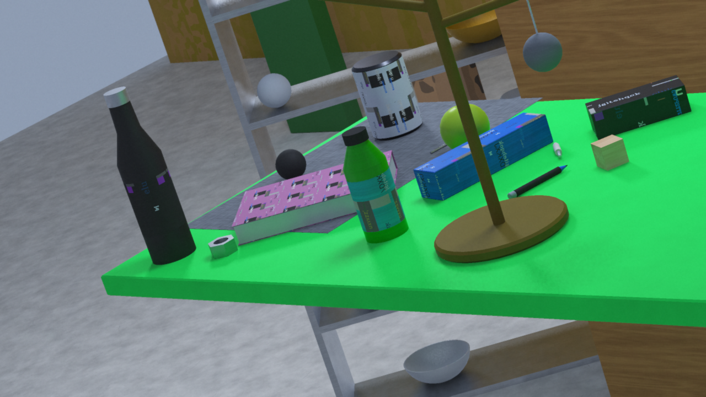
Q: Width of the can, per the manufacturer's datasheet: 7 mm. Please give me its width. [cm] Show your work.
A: 7 mm can't be right, so I'll go by the picture.
Distance from the camera: about 266.7 cm
Edges: (362, 104), (412, 87)
Apparent span = sqrt((412 - 362)^2 + (104 - 87)^2) = 53 px
Focal length: about 1910 px
Real span = distance from the camera * apparent span / focal length = 266.7 * 53 / 1910 = 7.4 cm
